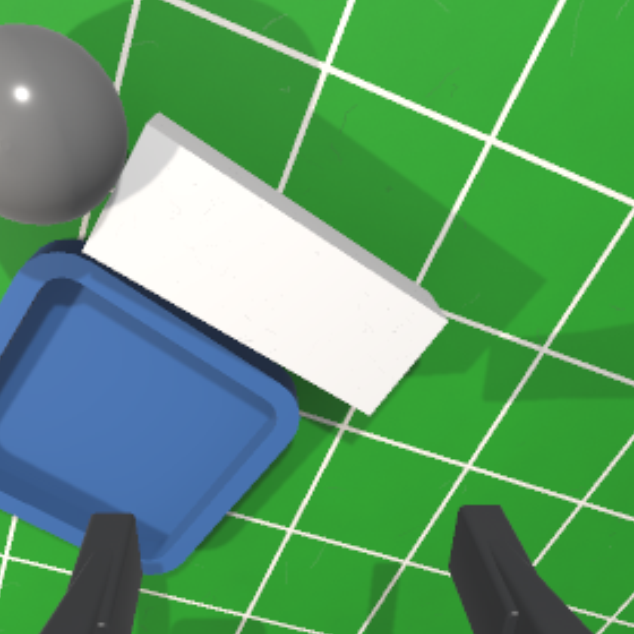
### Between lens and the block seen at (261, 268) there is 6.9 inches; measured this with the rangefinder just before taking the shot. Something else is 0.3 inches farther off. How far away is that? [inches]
7.2 inches.

